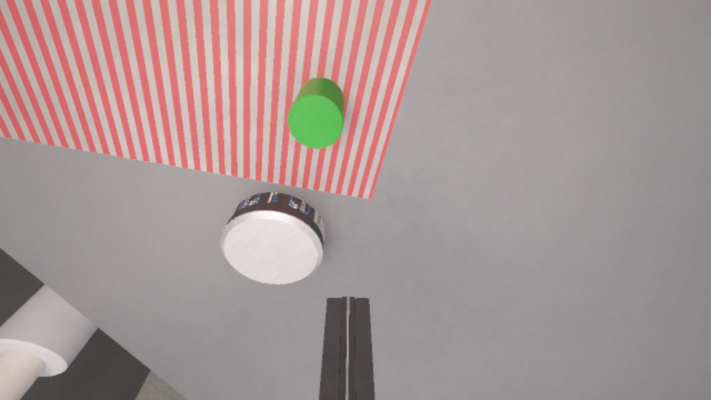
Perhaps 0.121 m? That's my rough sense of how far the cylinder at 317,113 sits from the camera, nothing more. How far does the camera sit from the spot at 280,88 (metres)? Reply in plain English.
The distance between the lens and the spot at 280,88 is 0.201 m.
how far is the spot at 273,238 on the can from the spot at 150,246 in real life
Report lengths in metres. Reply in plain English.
From the spot at 273,238 on the can to the spot at 150,246 it is 0.144 m.
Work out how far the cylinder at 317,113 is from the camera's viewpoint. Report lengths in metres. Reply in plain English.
Relative to the camera, the cylinder at 317,113 sits at a depth of 0.168 m.
